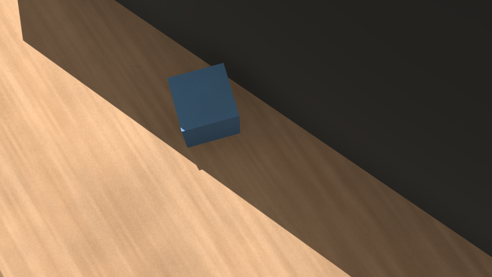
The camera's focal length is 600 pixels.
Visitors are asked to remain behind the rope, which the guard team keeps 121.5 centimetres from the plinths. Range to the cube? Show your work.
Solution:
True size ≈ 2.7 cm
Opposite edges: (176, 113), (233, 97)
Apparent size = √((233 − 176)² + (113 − 97)²) = 59 px
Distance from the camera = focal length × true size / apparent size = 600 × 2.7 / 59 = 27.5 cm
